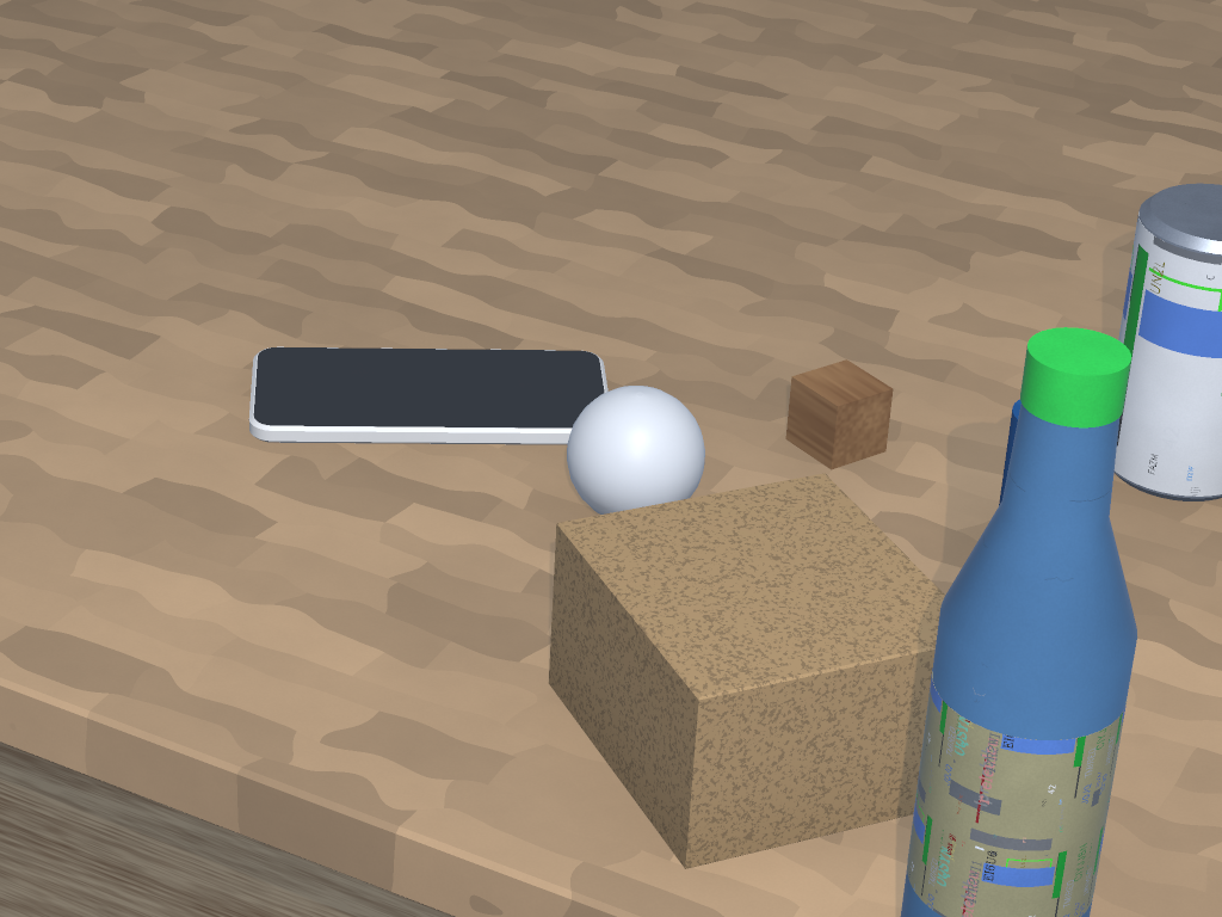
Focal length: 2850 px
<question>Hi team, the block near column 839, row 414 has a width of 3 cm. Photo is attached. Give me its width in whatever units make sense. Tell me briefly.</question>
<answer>Using the given value, 3 cm.</answer>
